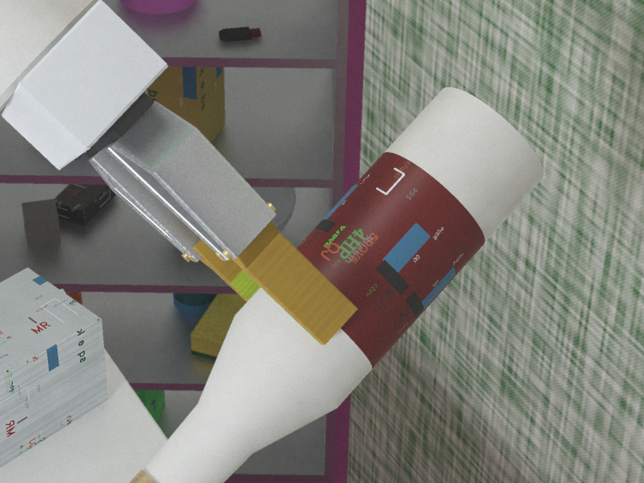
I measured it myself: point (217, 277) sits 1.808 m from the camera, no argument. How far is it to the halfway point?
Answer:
Going by the figure you gave, it's 0.904 m.
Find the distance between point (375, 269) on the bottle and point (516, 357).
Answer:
I get 0.42 m.
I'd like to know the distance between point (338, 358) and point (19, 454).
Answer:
Straight line: 0.366 m.
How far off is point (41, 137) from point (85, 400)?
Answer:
Straight line: 0.348 m.
